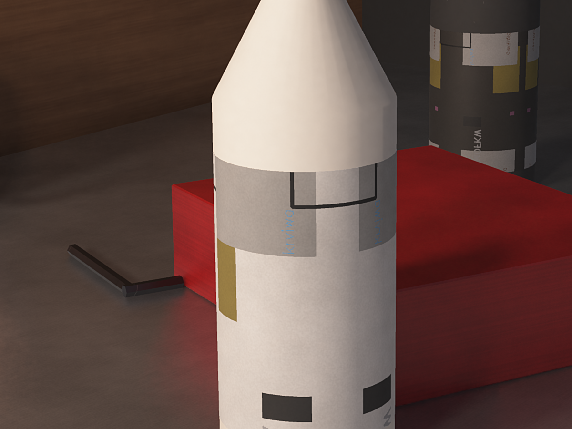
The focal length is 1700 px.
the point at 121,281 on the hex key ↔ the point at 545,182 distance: 31.4 centimetres.
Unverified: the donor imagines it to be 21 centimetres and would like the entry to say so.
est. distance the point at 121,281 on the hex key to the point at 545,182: 31.4 centimetres.
